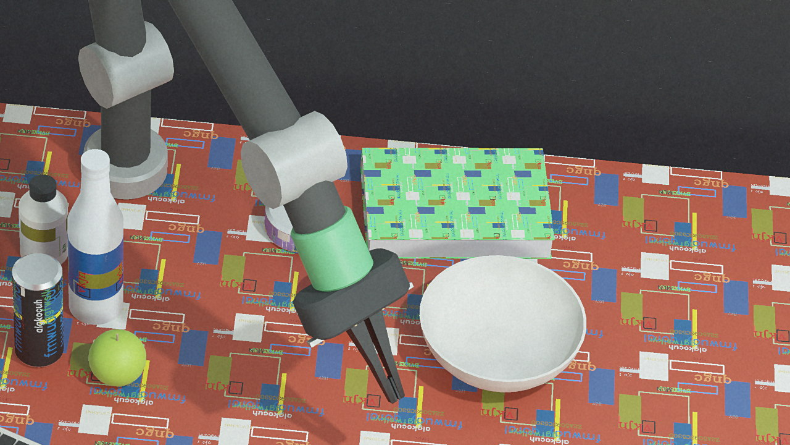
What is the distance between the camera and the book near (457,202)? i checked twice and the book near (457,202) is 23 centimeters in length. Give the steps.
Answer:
True size = 23.0 cm (given)
Edge pixels: (363, 203), (549, 203)
Size in the image = 549 - 363 = 186 px
Focal length ≈ 3040 px
Distance from the camera = focal length · true size / size in the image = 3040 · 23.0 / 186 = 375.9 cm
